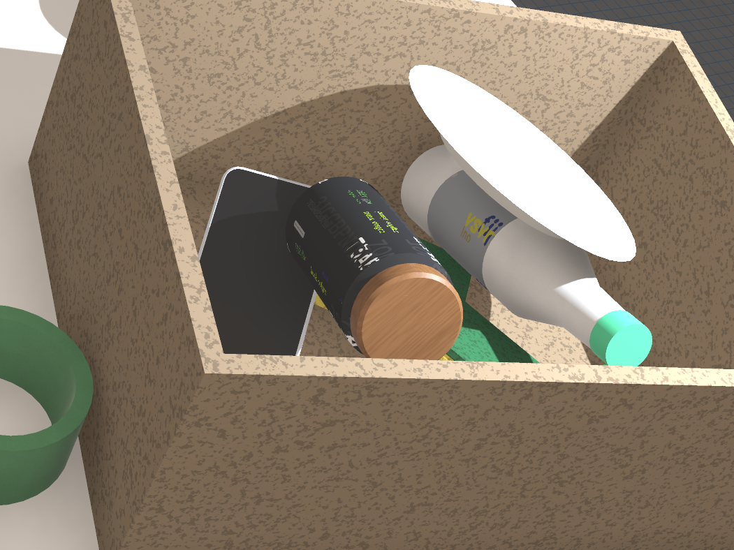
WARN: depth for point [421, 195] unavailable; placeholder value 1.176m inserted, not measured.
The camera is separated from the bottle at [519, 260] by 0.917m.
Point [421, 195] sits 1.012m from the camera.
